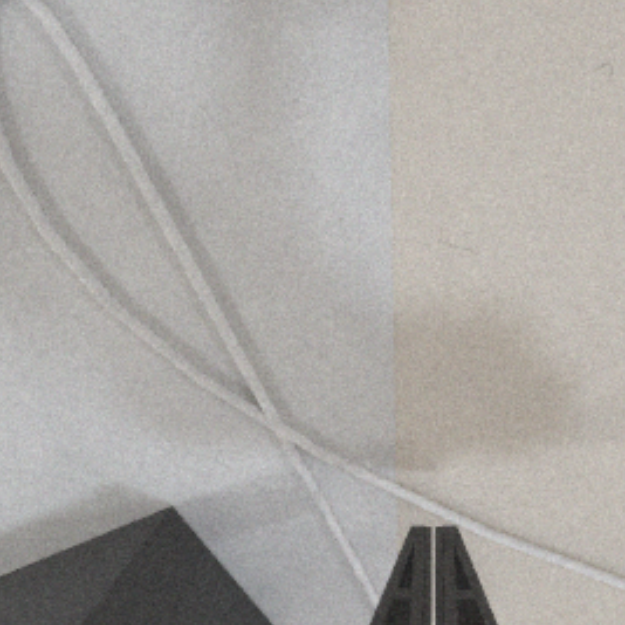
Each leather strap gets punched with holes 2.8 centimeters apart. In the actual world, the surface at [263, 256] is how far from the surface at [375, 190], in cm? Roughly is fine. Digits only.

4

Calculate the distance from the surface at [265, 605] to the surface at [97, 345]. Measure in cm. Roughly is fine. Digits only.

12

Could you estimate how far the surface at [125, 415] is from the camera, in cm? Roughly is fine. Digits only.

18

